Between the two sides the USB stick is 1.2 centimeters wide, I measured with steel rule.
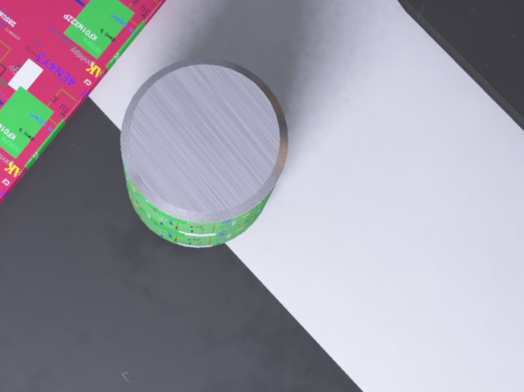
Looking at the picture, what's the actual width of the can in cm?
Approximately 7.3 centimeters.
